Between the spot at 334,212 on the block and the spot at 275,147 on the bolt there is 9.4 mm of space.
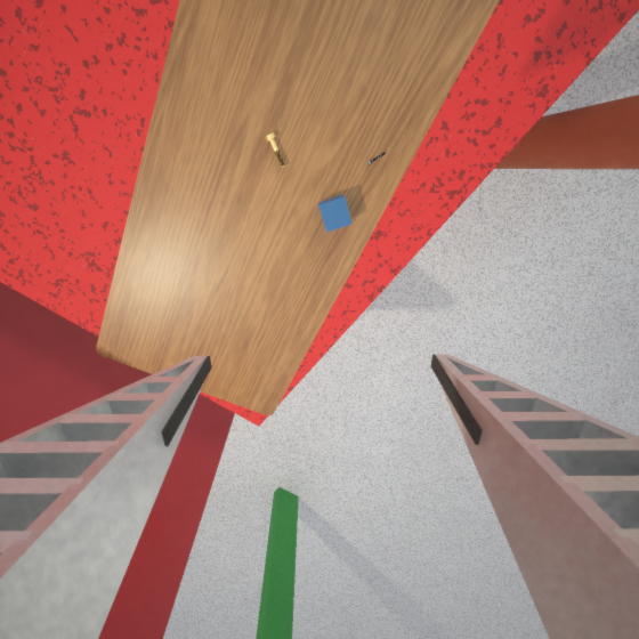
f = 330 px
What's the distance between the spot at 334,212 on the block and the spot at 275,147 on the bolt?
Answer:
It looks closer to 9.4 centimetres, so I'd double-check that 9.4 mm.
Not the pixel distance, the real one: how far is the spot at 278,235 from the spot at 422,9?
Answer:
approx 26.1 centimetres
